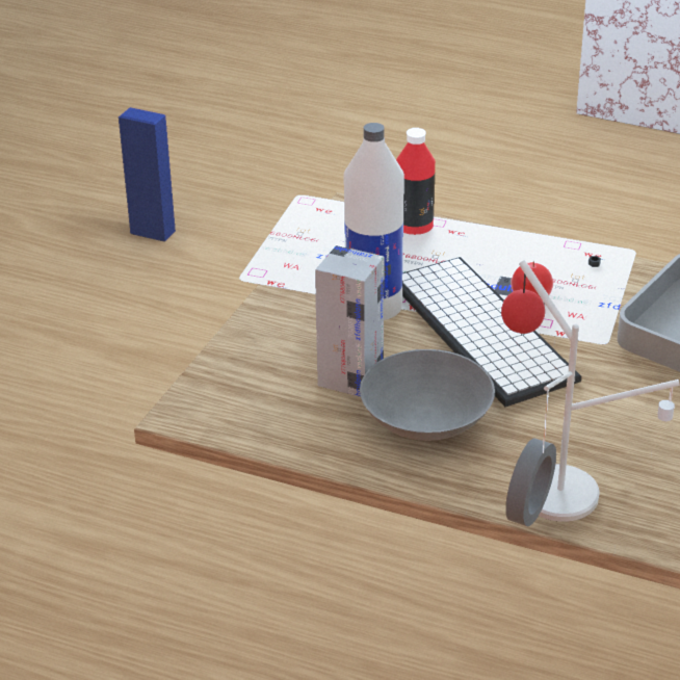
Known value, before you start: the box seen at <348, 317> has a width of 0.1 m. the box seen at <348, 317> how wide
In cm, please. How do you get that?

Physical size ≈ 10.0 cm (your figure)
So the width is 10.0 cm.
